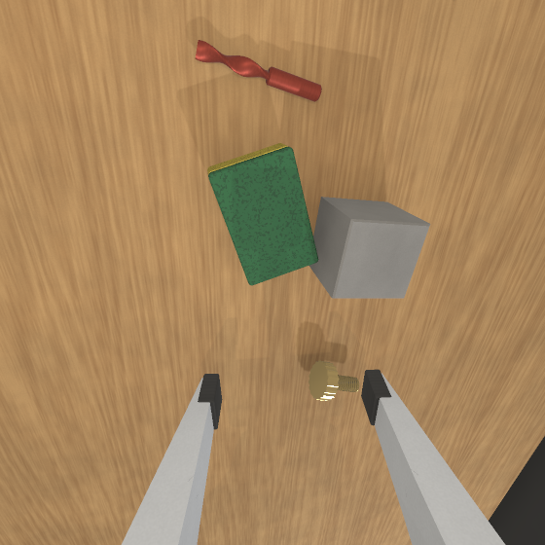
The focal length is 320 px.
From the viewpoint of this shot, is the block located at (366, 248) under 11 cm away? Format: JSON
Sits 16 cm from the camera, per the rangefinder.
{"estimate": false}

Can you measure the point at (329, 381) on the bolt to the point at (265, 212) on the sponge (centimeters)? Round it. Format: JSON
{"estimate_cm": 14}

